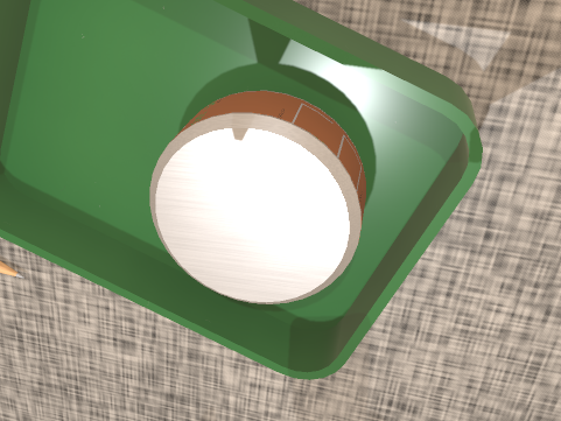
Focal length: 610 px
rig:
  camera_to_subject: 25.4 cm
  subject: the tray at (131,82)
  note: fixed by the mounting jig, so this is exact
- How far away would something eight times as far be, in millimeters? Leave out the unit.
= 2032
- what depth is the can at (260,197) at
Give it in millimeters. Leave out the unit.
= 228
